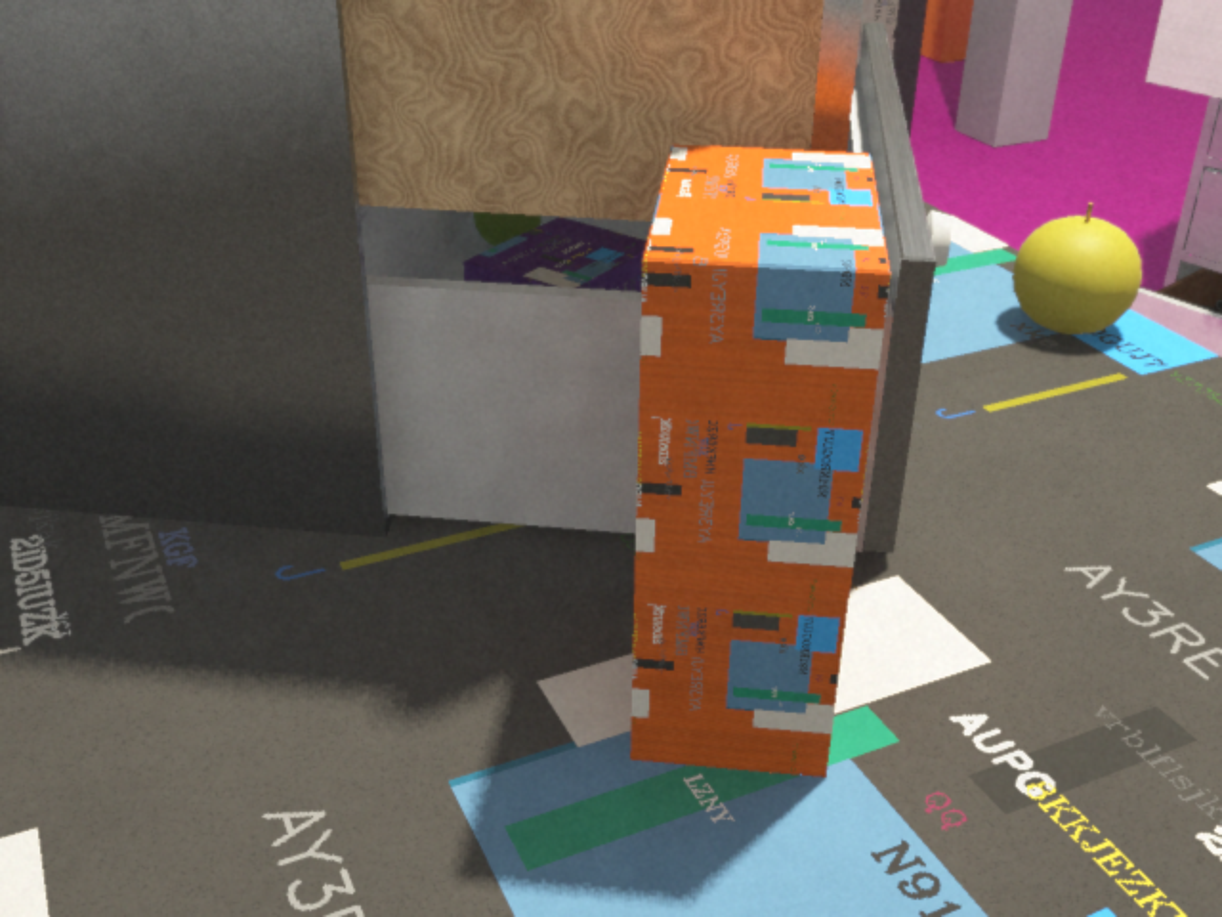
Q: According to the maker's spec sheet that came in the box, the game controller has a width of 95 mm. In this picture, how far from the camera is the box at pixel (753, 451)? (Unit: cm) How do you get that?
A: Physical span ≈ 6.2 cm
Opposite edges: (639, 455), (866, 466)
Apparent span = √((866 - 639)² + (466 - 455)²) = 227 px
Focal length ≈ 1320 px
Depth = focal length × physical span / apparent span = 1320 × 6.2 / 227 = 36.1 cm
